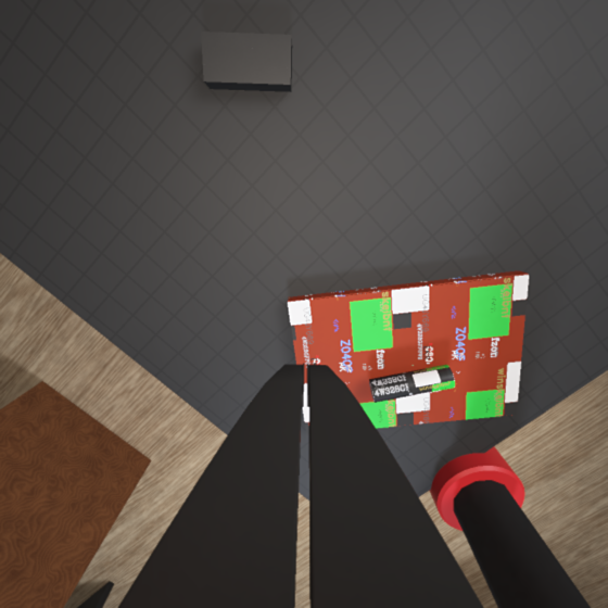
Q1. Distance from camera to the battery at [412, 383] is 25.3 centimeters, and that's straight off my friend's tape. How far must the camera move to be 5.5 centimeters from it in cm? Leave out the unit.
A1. 19.8

